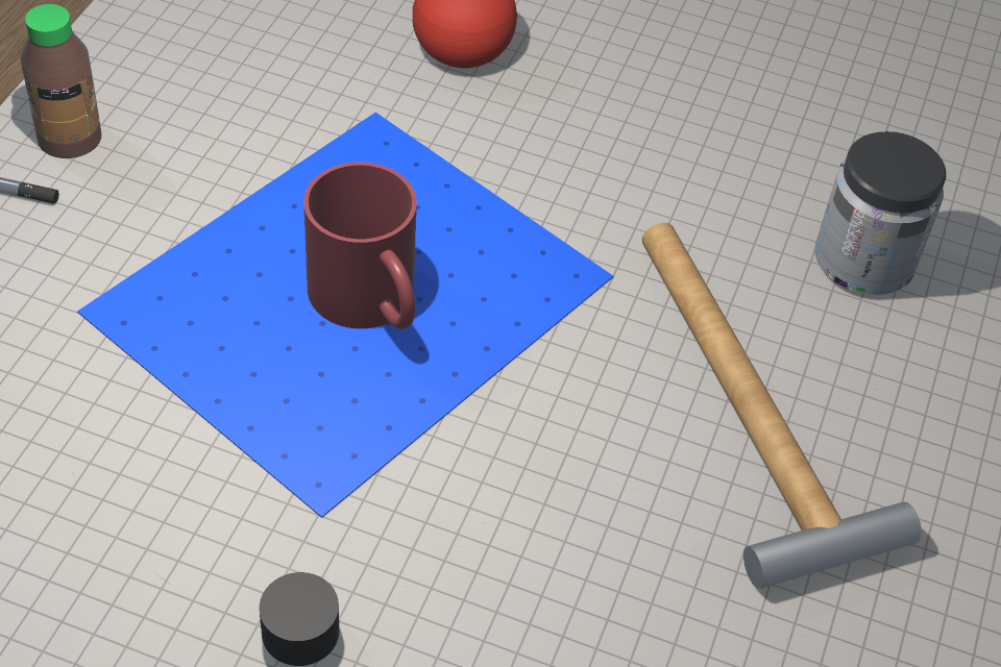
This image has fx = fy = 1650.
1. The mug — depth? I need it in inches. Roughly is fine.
About 43 inches from the camera.
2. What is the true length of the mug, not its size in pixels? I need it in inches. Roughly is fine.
4 inches.
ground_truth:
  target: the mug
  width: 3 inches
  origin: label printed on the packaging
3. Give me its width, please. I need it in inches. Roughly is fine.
You said it's 3 inches.
